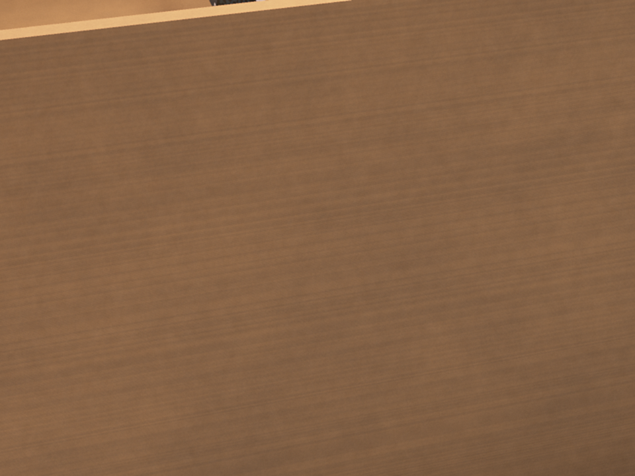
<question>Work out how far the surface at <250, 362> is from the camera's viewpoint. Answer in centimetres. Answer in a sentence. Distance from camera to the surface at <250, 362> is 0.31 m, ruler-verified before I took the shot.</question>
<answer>That's 31 cm.</answer>
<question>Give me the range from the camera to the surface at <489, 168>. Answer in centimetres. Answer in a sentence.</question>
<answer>The camera is 29.7 cm from the surface at <489, 168>.</answer>
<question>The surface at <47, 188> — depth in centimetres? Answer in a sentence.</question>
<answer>That's 26.5 cm.</answer>
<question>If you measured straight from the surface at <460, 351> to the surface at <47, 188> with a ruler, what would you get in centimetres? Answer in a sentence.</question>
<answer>I get 13.1 cm.</answer>
